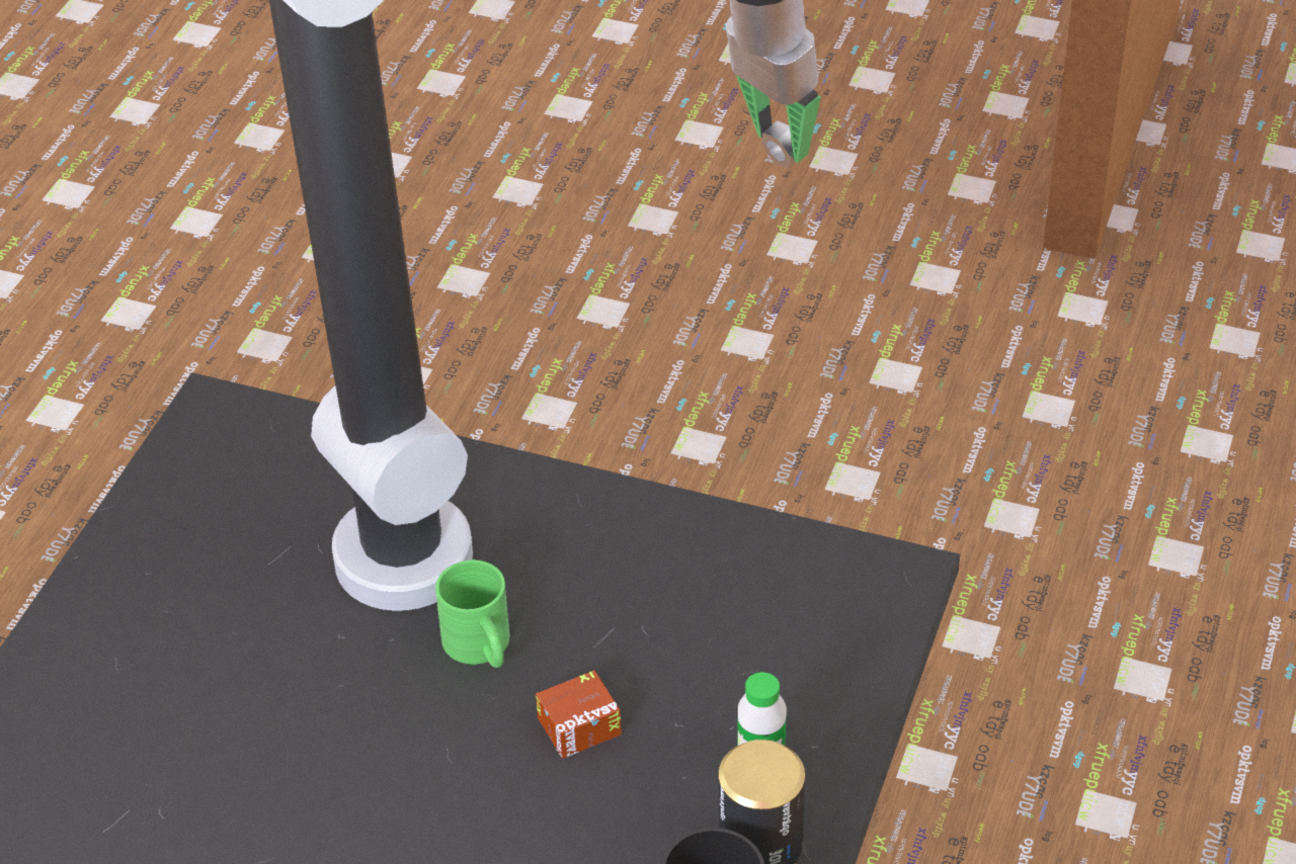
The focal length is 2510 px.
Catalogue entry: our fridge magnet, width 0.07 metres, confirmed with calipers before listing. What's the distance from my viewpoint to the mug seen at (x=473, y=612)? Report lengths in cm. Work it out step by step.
Actual size ≈ 6.3 cm
Edge pixels: (440, 617), (506, 611)
Apparent size = √((506 - 440)² + (617 - 611)²) = 66 px
Depth = focal length · actual size / apparent size = 2510 · 6.3 / 66 = 239.6 cm
